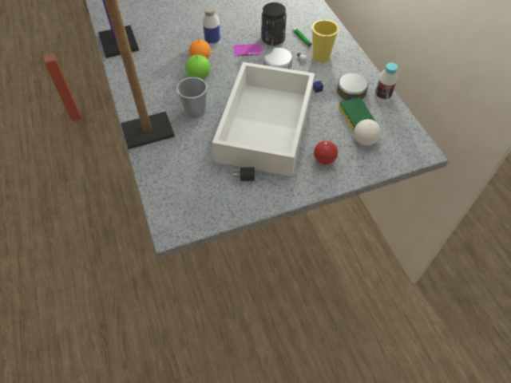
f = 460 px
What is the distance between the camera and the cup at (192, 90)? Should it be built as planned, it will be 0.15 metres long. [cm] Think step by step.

Real span ≈ 10.5 cm
Opposite edges: (191, 77), (191, 117)
Span in pixels = 117 − 77 = 40 px
Distance from the camera = focal length × real span ÷ span in pixels = 460 × 10.5 ÷ 40 = 120.8 cm
